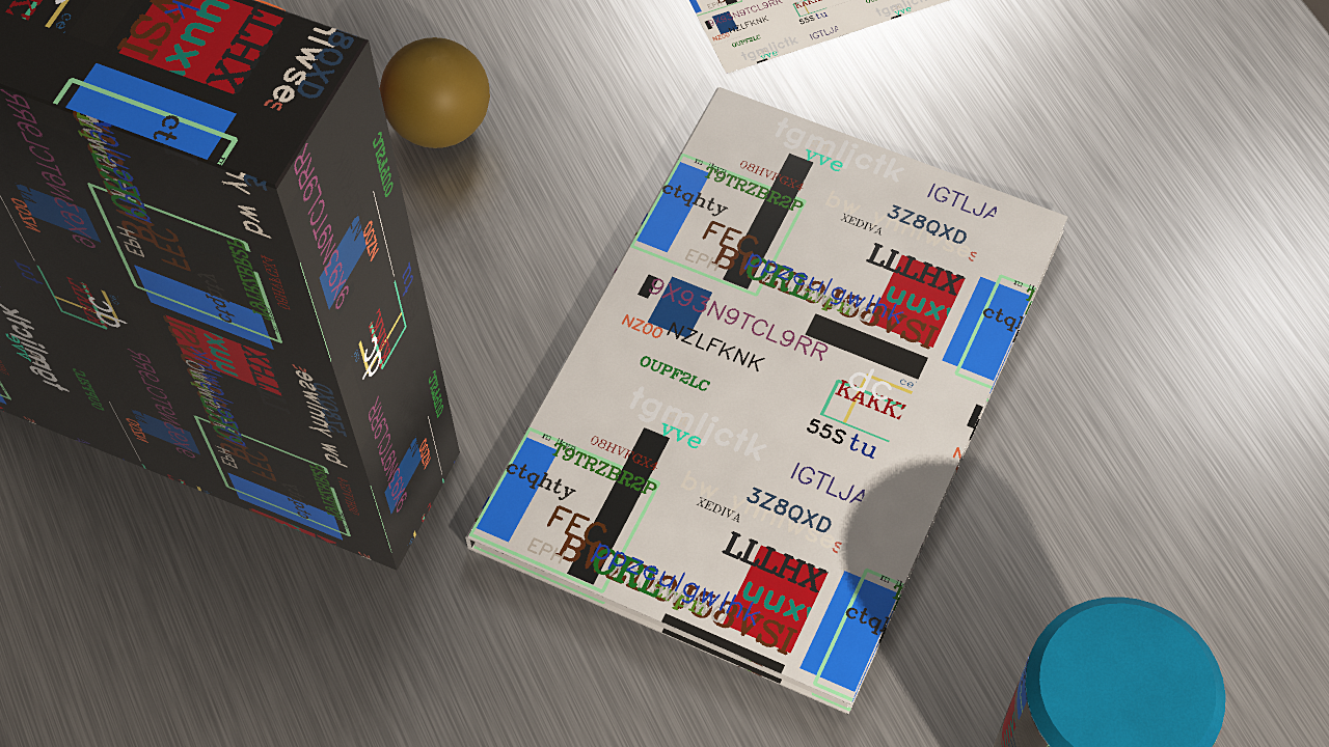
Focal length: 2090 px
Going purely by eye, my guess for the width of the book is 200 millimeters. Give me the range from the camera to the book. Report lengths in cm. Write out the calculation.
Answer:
Physical size: about 16.7 cm
Opposite edges: (595, 305), (957, 467)
Size in pixels = sqrt((957 - 595)^2 + (467 - 305)^2) = 397 px
Distance from the camera = focal length * physical size / size in pixels = 2090 * 16.7 / 397 = 87.9 cm
